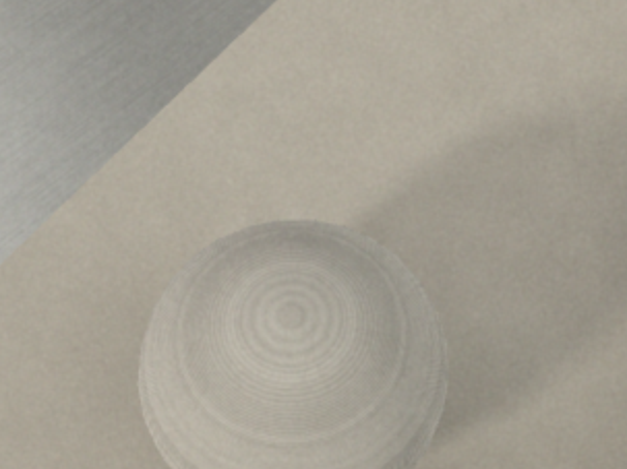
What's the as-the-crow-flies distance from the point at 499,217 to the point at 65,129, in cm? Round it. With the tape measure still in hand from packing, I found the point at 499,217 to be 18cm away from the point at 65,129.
18cm
